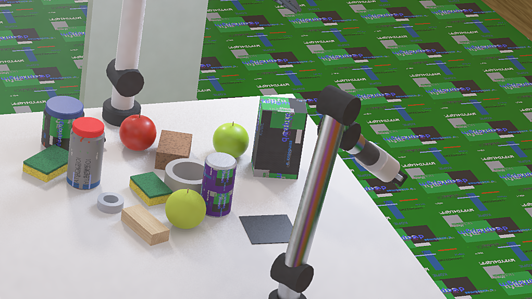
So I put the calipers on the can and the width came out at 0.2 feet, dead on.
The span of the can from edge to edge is 0.2 feet.
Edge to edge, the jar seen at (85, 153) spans 0.2 feet.
